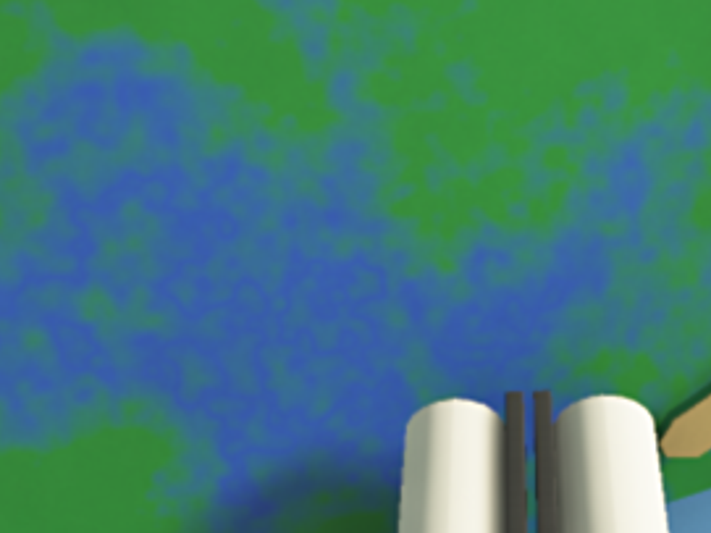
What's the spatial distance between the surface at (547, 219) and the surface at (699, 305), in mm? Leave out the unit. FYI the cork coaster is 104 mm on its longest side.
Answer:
21
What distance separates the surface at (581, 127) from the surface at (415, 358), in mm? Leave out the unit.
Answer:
32
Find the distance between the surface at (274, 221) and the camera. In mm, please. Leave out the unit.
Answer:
133
